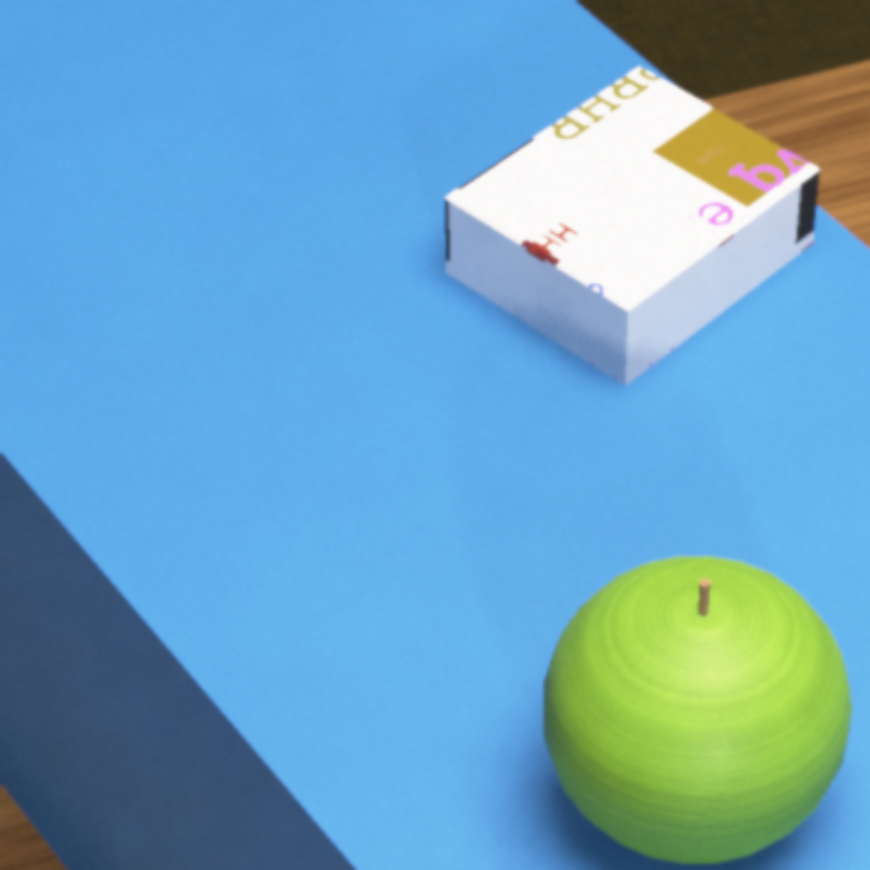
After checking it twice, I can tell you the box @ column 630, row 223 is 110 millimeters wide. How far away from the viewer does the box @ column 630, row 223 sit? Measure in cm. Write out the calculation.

Actual size = 11.0 cm (from the question)
Edges: (509, 311), (747, 130)
Size in pixels = √((747 - 509)² + (311 - 130)²) = 299 px
Focal length ≈ 3020 px
Depth = focal length × actual size / size in pixels = 3020 × 11.0 / 299 = 111.1 cm
